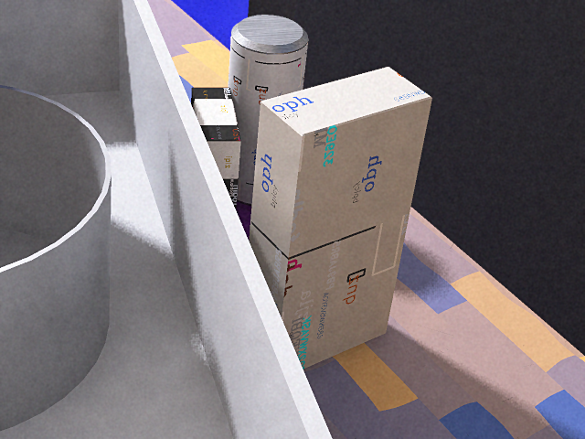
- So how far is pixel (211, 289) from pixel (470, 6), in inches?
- approx. 22.9in
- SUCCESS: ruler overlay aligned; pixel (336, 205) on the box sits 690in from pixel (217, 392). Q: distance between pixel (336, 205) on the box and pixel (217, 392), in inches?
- It looks closer to 5.5in, so I'd double-check that 690in.
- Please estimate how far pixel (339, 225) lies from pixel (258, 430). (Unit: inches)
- approx. 4.9in
